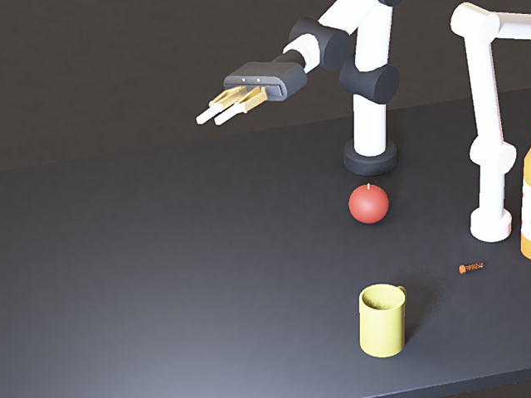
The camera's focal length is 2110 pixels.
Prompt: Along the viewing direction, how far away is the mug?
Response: 3.46 meters

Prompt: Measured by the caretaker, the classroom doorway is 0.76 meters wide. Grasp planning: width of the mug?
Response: 0.07 meters

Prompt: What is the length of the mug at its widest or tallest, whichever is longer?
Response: 0.12 meters

